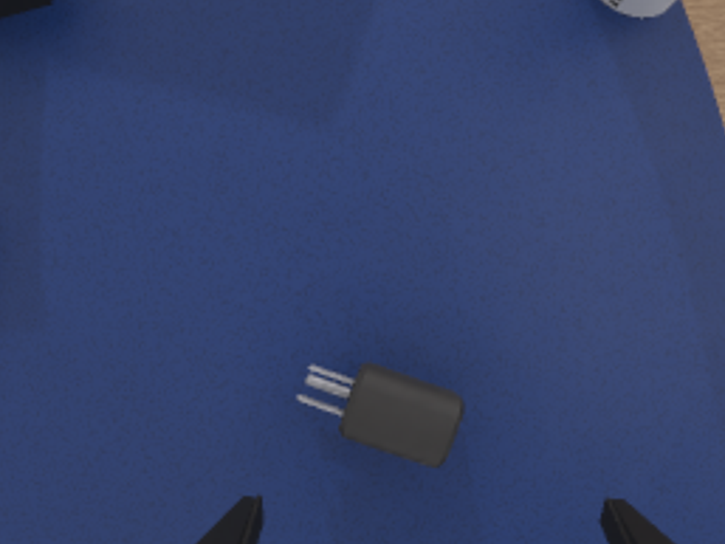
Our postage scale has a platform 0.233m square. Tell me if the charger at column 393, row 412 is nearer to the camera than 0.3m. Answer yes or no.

yes

